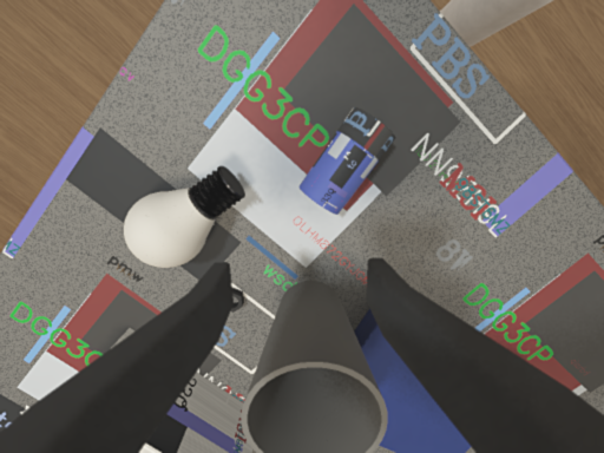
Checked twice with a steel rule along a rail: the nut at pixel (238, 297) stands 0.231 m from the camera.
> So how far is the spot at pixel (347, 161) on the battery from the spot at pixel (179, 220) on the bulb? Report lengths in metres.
0.107 m
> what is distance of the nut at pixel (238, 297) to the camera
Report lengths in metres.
The camera is 0.231 m from the nut at pixel (238, 297).
